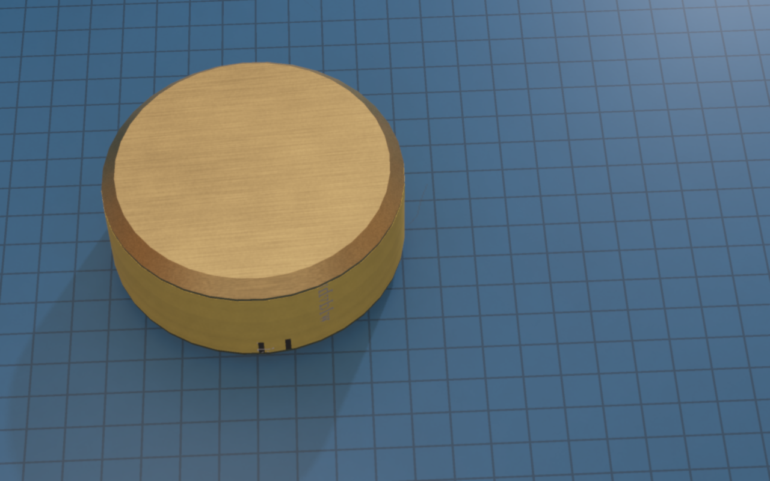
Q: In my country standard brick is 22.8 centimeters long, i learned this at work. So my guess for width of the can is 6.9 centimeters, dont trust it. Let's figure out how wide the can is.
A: That'd be about 8.3 centimeters.
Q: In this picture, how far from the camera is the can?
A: Around 54 centimeters.
